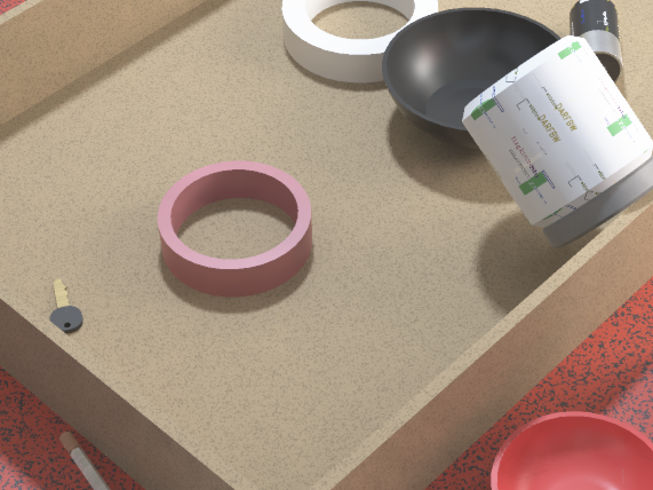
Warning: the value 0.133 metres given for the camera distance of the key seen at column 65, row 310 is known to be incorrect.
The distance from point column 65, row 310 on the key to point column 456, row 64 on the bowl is 0.318 metres.
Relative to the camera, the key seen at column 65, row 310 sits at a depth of 0.819 metres.
